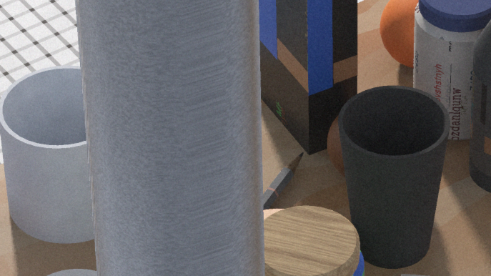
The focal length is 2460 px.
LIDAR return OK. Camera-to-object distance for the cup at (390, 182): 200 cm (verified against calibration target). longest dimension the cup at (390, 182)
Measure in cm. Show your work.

Distance from the camera = 200.0 cm, as given
Opposite edges: (389, 85), (413, 264)
Apparent size = sqrt((413 - 389)^2 + (264 - 85)^2) = 181 px
True size = distance from the camera * apparent size / focal length = 200.0 * 181 / 2460 = 14.7 cm
